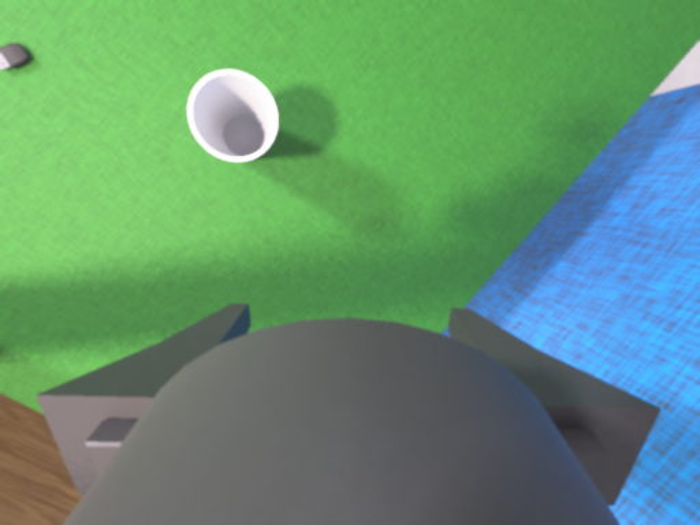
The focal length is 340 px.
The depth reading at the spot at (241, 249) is 405 millimeters.
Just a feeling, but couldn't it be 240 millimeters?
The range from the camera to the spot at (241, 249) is 405 millimeters.
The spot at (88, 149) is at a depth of 351 millimeters.
